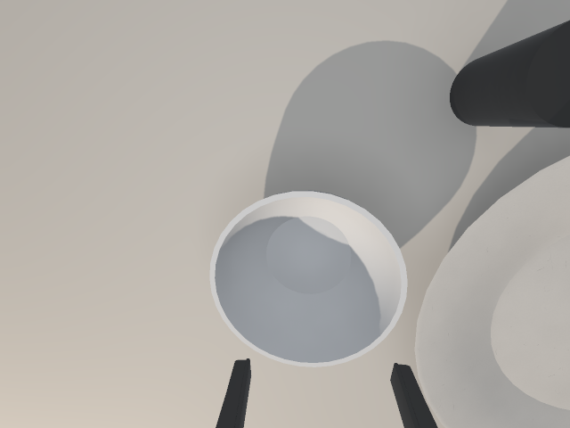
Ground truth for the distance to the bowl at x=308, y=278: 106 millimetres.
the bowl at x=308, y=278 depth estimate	106 millimetres
